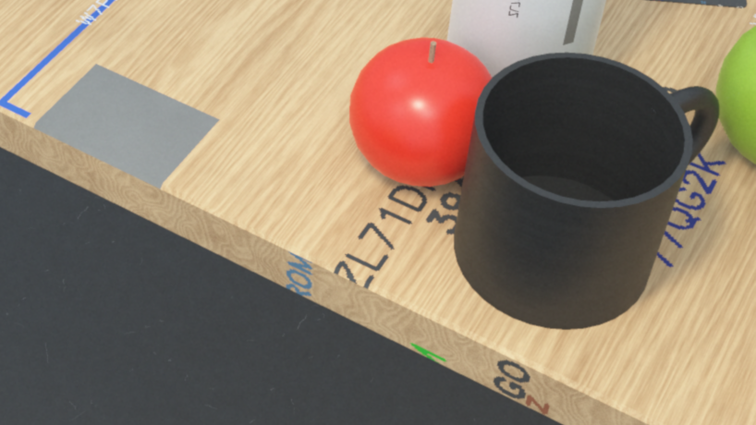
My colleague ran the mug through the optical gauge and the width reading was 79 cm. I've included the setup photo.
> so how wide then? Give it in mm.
Roughly 79mm. The 79 cm figure must have the wrong number or unit.
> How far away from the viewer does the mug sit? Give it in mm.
approximately 592mm
